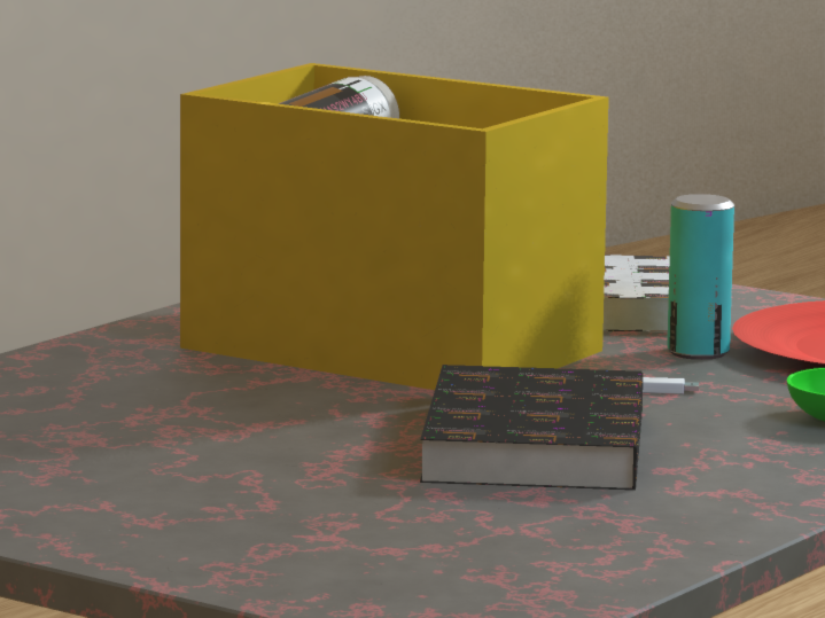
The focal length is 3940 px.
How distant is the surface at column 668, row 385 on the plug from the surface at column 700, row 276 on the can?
0.14 m.
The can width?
0.05 m.
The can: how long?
0.14 m.
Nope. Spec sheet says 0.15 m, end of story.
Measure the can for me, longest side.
0.15 m.
